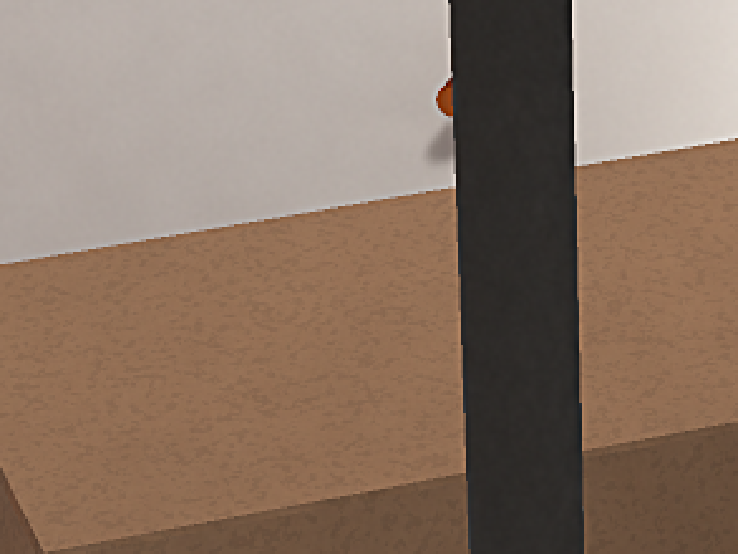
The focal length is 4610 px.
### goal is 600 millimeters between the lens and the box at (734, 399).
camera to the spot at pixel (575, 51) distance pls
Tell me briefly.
Roughly 827 millimeters from the viewpoint.

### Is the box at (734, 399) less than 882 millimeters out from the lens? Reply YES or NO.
YES

